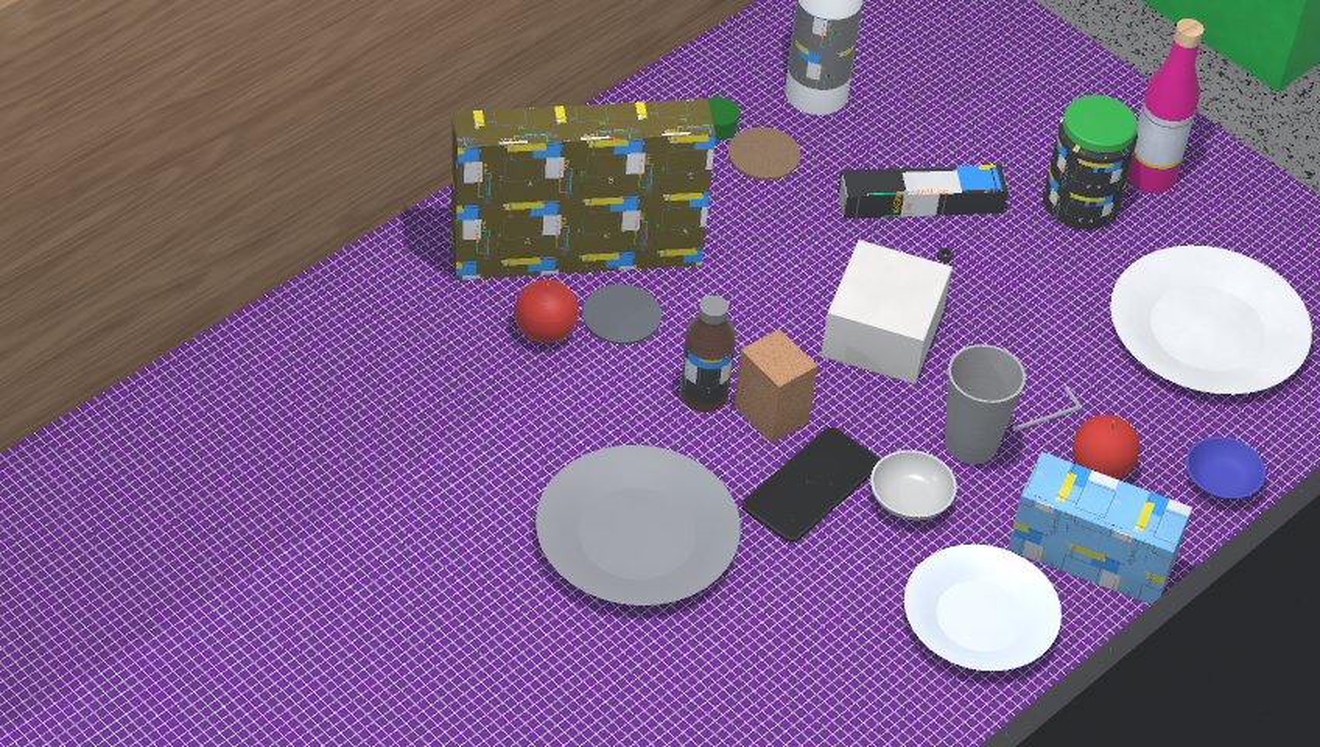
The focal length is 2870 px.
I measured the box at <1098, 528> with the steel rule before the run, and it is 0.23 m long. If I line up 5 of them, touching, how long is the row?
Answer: 1.15 m
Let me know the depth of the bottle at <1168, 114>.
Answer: Approx. 4.51 m
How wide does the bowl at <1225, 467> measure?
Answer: Approx. 0.11 m
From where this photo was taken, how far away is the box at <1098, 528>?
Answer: Approx. 4.01 m
